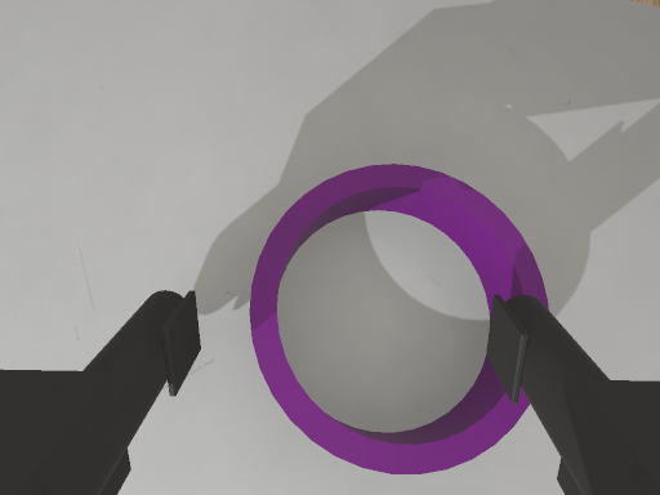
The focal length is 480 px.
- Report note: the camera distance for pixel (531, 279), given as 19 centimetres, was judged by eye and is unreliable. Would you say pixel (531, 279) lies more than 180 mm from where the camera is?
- No.
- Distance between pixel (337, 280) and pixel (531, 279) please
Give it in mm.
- Approximately 63 mm.
